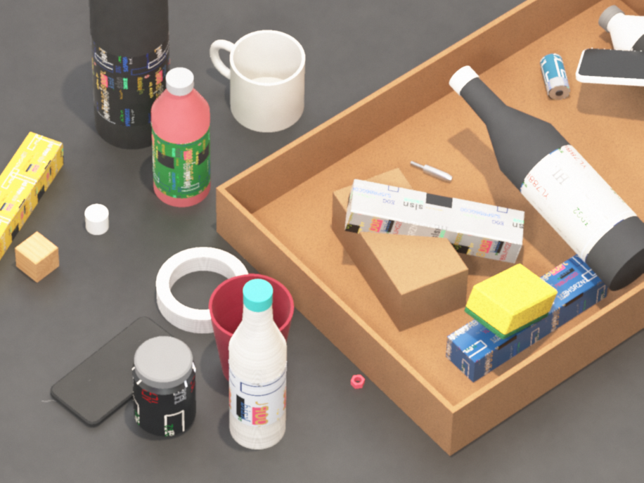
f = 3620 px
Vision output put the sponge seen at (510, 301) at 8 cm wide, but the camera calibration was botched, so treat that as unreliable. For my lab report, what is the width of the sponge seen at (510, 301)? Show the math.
Distance from the camera ≈ 388.2 cm
Opposite edges: (483, 281), (537, 321)
Apparent size = √((537 - 483)² + (321 - 281)²) = 67 px
Real size = distance from the camera × apparent size / focal length = 388.2 × 67 / 3620 = 7.2 cm
